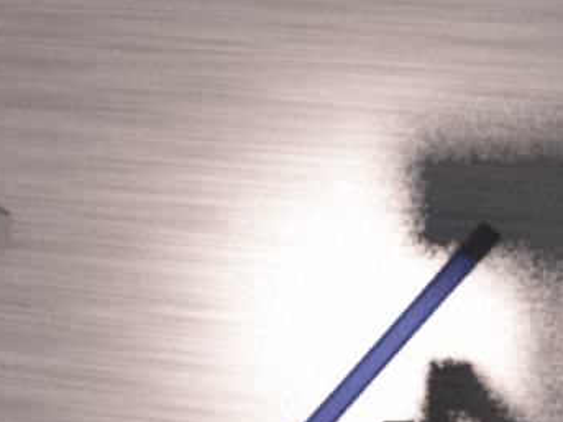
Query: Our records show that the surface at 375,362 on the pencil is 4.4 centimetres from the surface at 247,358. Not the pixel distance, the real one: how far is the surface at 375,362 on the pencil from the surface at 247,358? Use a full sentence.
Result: The segment joining the surface at 375,362 on the pencil and the surface at 247,358 has a length of 4.4 centimetres.
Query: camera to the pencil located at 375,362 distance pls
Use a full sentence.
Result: The z-distance from the camera to the pencil located at 375,362 is 21.1 centimetres.
